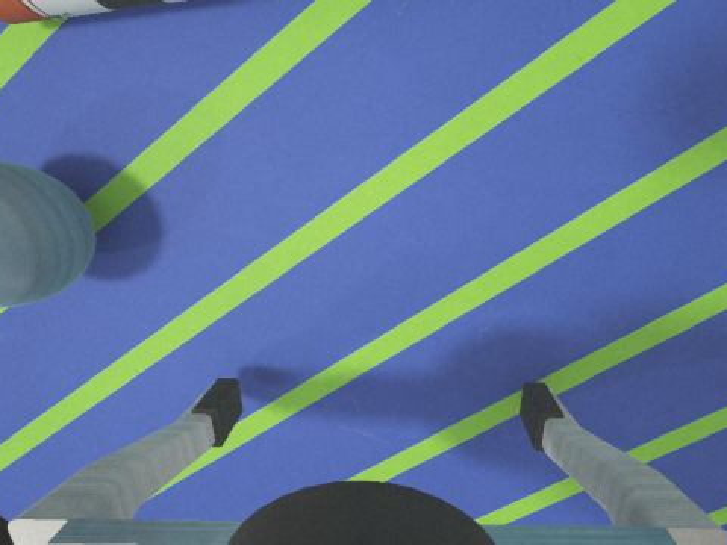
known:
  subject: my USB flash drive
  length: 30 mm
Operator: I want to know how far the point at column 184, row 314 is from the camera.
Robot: Approximately 139 mm.
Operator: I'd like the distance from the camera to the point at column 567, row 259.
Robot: Approximately 115 mm.
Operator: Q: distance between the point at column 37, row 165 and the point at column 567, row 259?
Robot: Approximately 167 mm.
